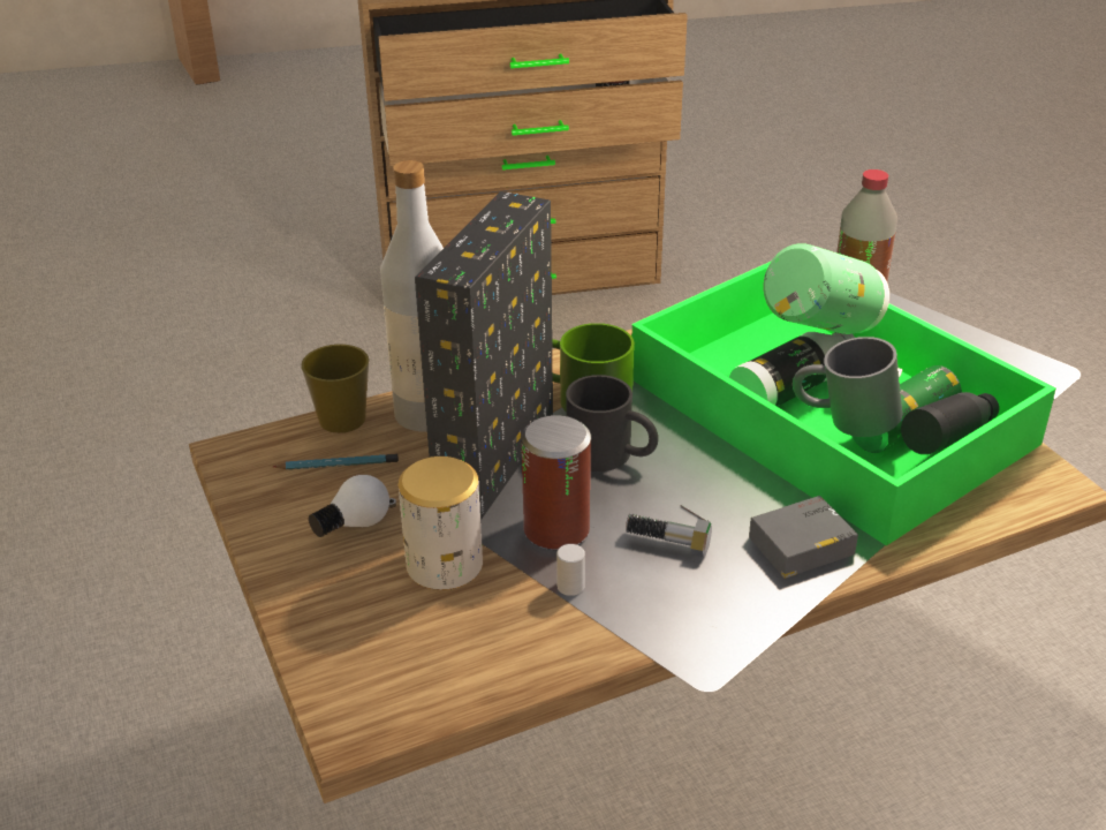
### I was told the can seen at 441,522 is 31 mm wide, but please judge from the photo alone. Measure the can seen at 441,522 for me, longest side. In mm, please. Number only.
126

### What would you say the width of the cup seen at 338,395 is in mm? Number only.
63

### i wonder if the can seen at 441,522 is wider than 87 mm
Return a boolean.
False

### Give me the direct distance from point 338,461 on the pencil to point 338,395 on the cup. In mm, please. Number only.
72

